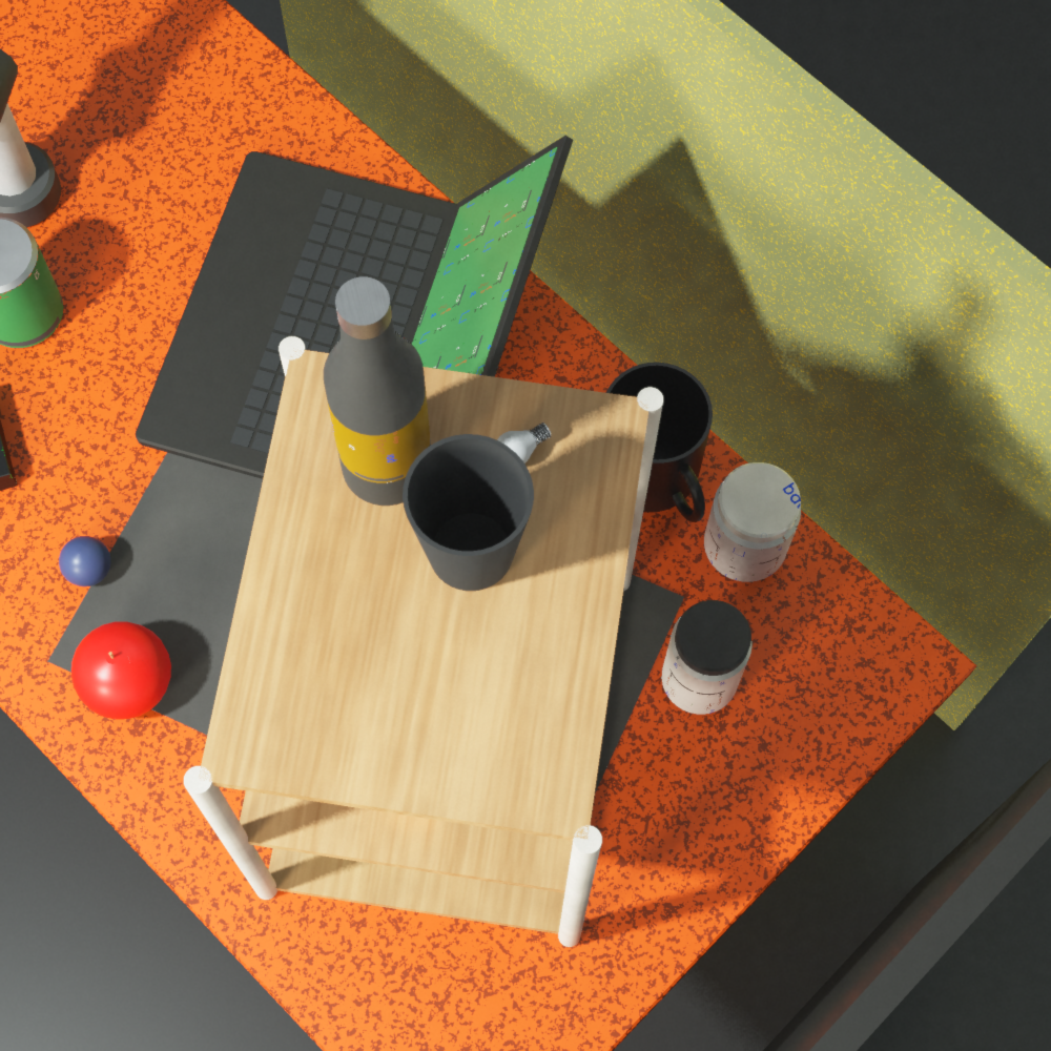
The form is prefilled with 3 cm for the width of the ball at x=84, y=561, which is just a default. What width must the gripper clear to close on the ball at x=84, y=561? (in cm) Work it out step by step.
Depth ≈ 161.0 cm
Edges: (59, 561), (110, 561)
Size in the image = 110 - 59 = 51 px
Focal length ≈ 1940 px
Real size = depth * size in the image / focal length = 161.0 * 51 / 1940 = 4.2 cm
